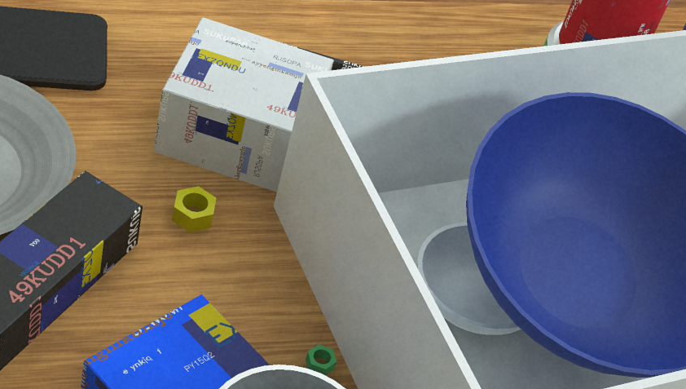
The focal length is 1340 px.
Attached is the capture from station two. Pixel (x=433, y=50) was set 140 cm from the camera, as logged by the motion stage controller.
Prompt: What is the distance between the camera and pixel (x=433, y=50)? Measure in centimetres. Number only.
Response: 140

